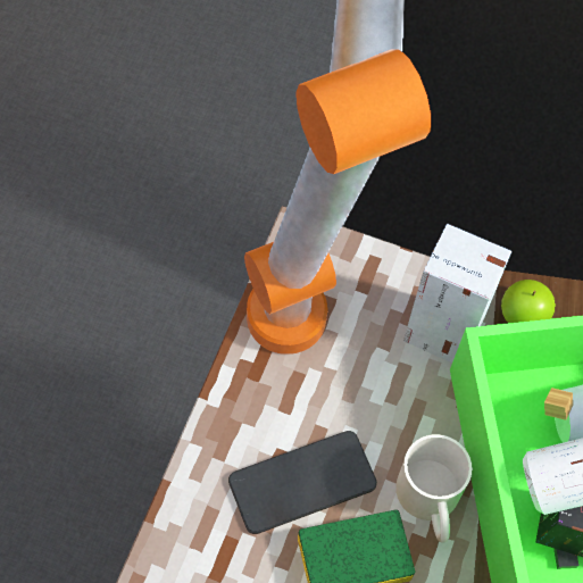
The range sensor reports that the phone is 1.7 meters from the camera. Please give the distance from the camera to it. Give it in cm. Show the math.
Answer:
Distance from the camera ≈ 170.0 cm (your figure)
No estimate is needed, so the answer is 170.0 cm.
